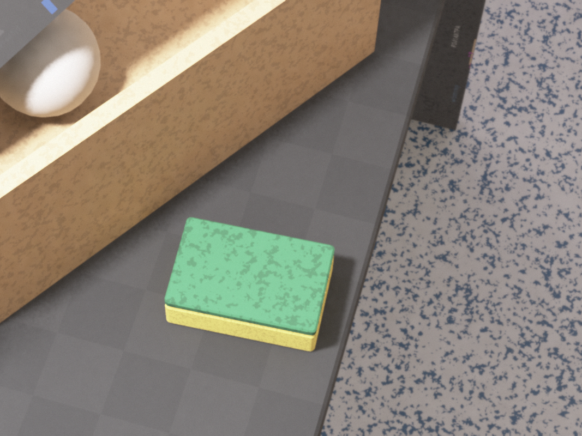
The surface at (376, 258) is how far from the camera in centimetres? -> The depth of the surface at (376, 258) is 192 cm.
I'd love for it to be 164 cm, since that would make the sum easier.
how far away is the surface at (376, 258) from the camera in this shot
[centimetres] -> The range from the camera to the surface at (376, 258) is 192 cm.
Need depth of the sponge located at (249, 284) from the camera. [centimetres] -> The sponge located at (249, 284) is at a depth of 86 cm.
